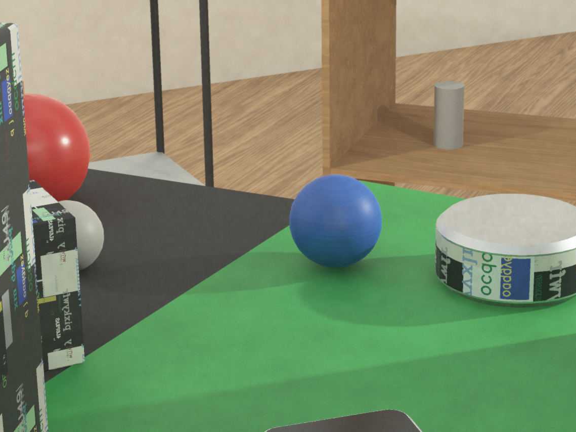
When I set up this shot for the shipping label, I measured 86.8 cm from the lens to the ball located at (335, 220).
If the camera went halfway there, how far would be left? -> That would be 43.4 cm.
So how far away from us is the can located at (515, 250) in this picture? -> The can located at (515, 250) sits 83.1 cm from the camera.
